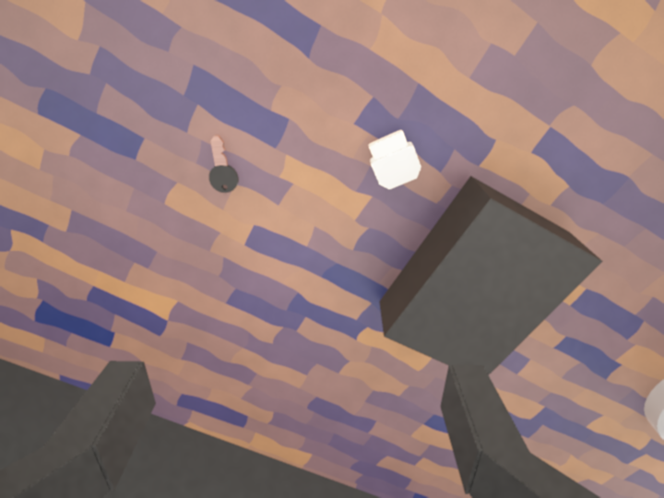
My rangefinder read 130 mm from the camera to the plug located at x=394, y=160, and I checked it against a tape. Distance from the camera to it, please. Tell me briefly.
The depth of the plug located at x=394, y=160 is 130 mm.
